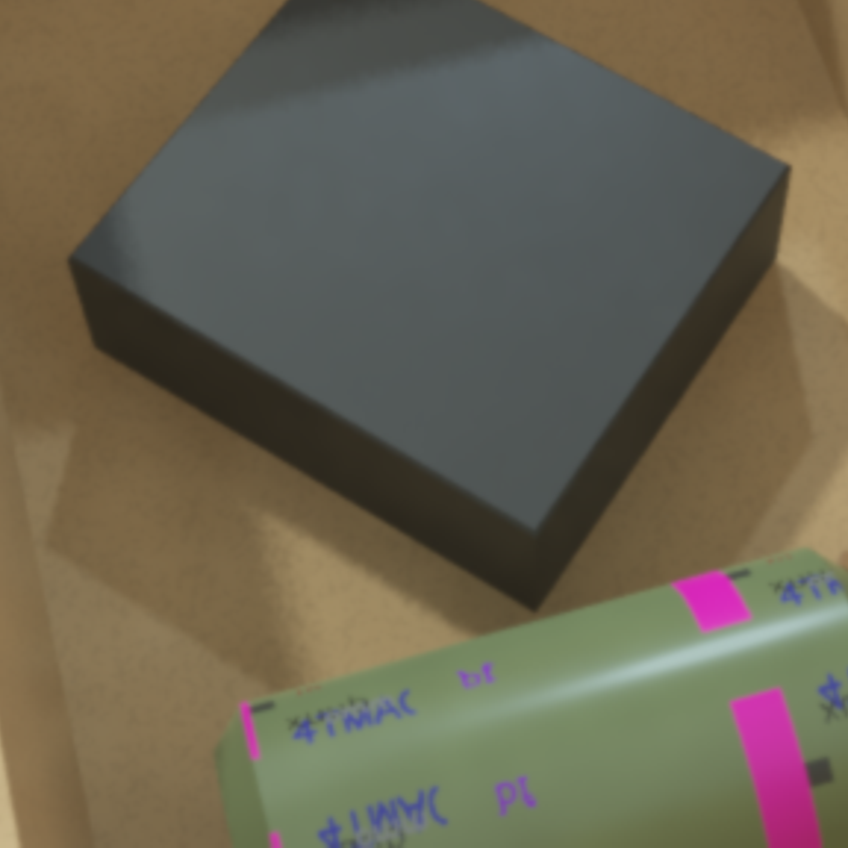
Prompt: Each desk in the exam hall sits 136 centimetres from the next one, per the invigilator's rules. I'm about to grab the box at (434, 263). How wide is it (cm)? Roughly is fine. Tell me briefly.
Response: 11 centimetres wide.

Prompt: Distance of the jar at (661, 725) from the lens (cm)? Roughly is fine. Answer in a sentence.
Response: It's 40 centimetres away.

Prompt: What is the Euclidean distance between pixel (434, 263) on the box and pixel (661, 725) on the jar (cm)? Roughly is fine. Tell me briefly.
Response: Around 11 centimetres.

